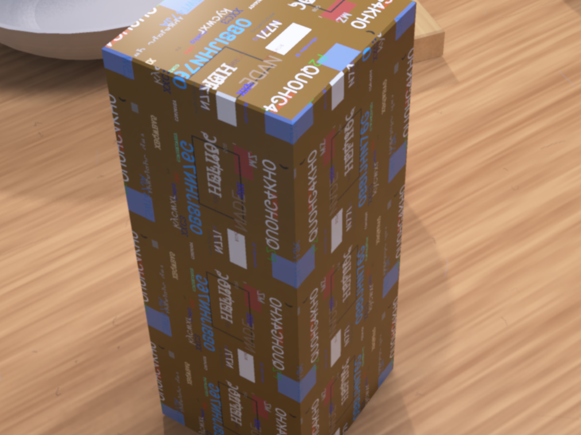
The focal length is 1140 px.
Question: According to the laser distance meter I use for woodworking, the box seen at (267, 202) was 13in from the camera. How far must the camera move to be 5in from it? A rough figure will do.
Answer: 8in

